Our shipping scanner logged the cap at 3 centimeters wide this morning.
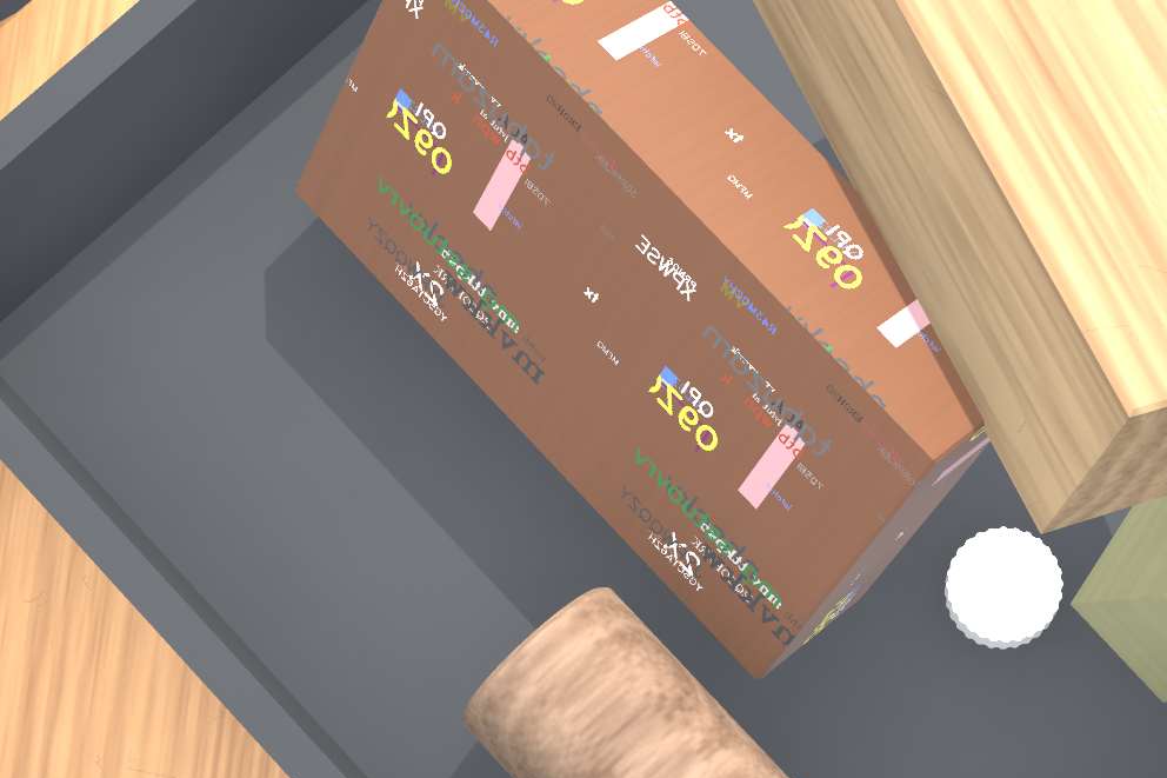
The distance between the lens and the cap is 79 centimeters.
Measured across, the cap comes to 3 centimeters.
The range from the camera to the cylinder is 74 centimeters.
